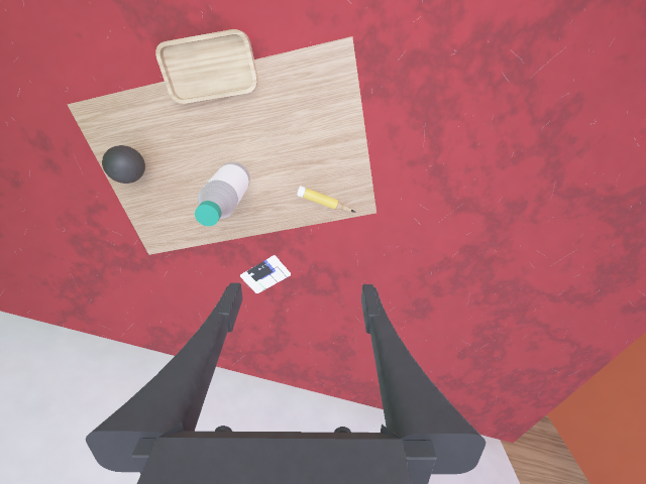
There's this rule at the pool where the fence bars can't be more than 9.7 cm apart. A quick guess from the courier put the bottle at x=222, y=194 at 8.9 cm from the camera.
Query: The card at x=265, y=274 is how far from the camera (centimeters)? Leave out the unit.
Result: 64.1
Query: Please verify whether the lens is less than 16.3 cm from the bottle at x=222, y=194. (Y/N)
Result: N.
